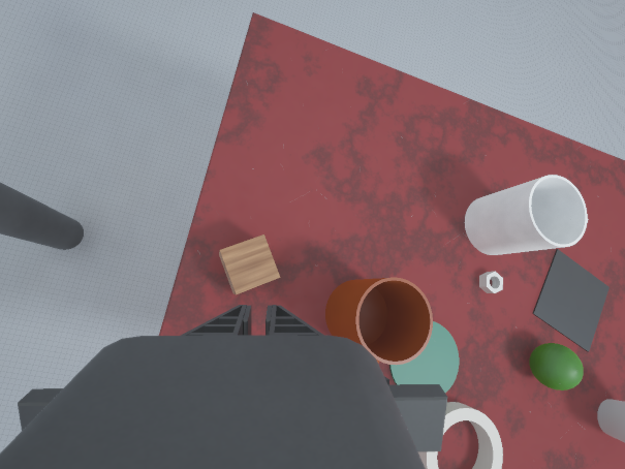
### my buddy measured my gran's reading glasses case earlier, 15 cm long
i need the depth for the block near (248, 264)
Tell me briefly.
Seen from the camera, the block near (248, 264) lies at a depth of 35.5 cm.

